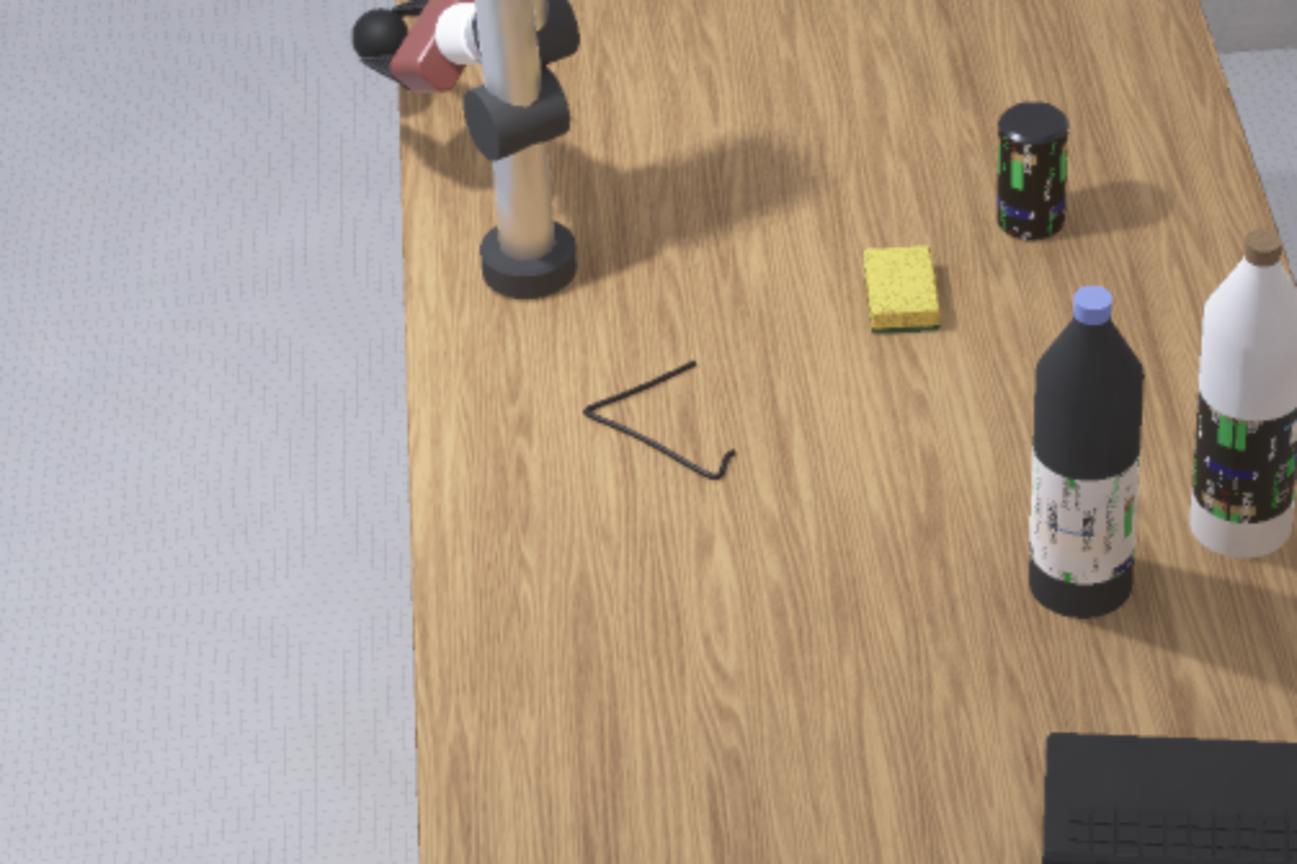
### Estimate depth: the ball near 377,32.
~11.3 ft

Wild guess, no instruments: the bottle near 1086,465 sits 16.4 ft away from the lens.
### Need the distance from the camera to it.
~9.4 ft

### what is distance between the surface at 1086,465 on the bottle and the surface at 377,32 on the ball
~3.1 ft

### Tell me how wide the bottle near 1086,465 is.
~0.3 ft

